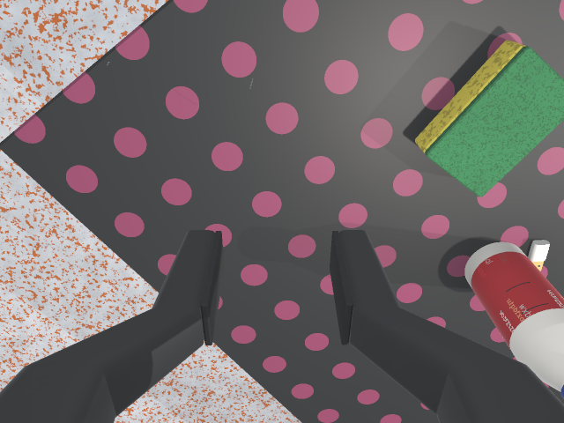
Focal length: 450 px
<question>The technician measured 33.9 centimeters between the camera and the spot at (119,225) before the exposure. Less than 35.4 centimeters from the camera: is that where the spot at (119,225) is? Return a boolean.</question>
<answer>true</answer>
